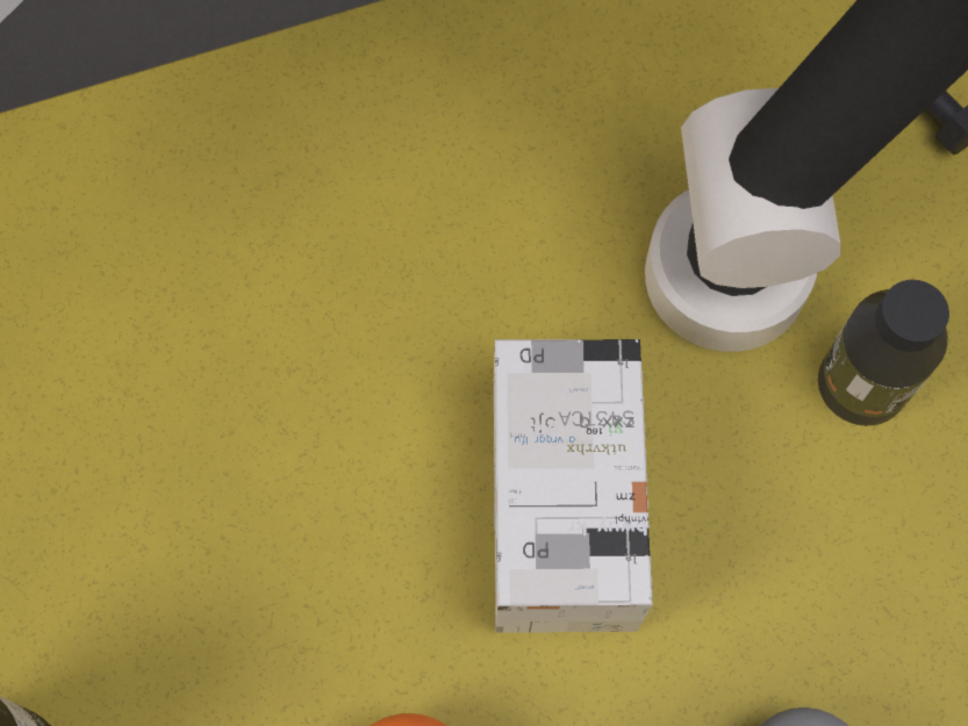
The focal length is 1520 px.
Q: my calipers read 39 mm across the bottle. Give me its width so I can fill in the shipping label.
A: 39 mm
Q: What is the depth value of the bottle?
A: Approx. 603 mm
